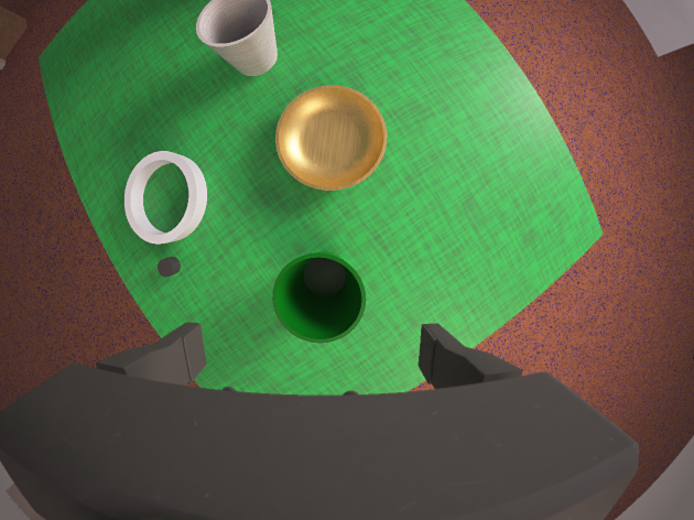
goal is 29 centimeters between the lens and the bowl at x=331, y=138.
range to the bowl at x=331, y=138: 27 centimeters
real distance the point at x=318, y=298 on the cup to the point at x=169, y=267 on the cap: 16 centimeters
